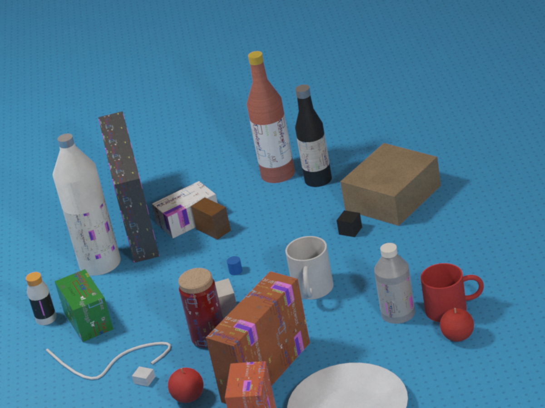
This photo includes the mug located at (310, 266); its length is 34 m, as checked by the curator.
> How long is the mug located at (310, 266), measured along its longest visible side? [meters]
About 0.12 m, going by the photo. Is 34 m a typo?
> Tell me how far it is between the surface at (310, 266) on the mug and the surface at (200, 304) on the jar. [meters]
around 0.24 m
